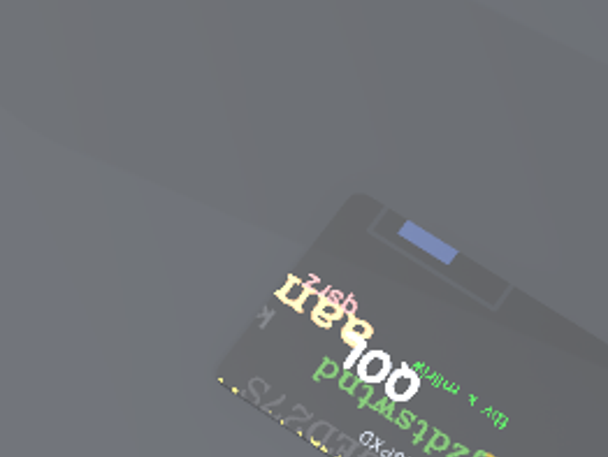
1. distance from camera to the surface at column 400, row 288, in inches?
Roughly 16.4 inches.
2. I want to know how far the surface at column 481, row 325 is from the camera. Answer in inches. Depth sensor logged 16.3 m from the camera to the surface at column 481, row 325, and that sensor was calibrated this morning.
I think there's been a mix-up: it looks like 16.3 inches, not 16.3 m.
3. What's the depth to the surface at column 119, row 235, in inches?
Roughly 16.5 inches.
